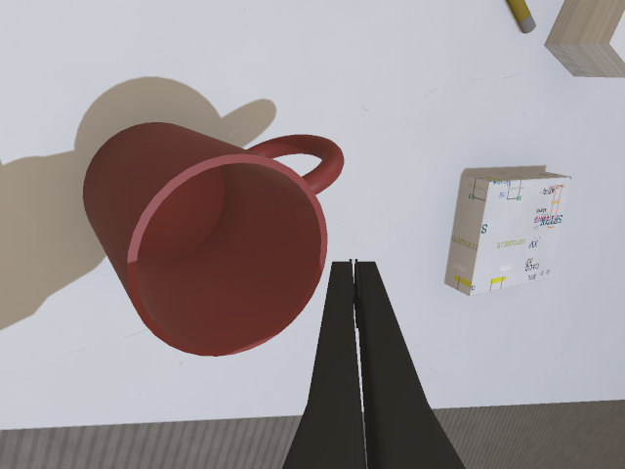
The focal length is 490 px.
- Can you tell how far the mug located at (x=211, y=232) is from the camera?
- 284 mm
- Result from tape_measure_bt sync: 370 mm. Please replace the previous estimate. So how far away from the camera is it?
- 370 mm
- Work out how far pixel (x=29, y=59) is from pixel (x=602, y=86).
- 586 mm
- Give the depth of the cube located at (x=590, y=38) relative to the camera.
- 469 mm
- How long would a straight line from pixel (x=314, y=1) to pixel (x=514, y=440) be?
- 3469 mm
